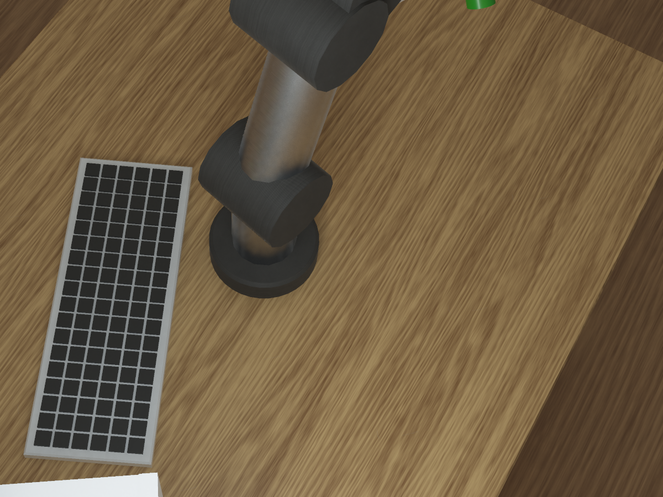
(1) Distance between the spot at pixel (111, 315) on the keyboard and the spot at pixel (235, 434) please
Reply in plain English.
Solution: Estimated: 0.19 m.
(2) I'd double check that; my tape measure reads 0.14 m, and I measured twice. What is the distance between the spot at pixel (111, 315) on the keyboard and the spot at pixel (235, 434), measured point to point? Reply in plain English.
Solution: It comes to 0.14 m.
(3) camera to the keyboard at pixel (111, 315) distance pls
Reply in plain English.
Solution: That's 0.95 m.
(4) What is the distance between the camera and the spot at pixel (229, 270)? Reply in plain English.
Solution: Depth: 0.96 m.
